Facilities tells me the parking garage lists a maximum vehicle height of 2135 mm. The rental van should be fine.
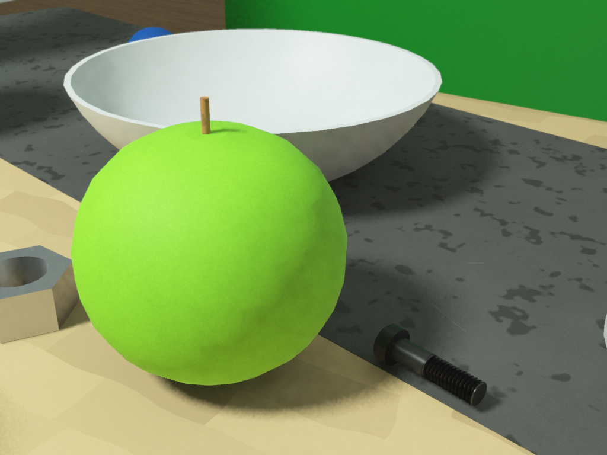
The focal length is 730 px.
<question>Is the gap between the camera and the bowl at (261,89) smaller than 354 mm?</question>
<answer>no</answer>
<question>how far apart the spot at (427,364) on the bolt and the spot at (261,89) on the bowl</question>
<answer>254 mm</answer>
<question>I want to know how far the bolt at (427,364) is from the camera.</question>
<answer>219 mm</answer>
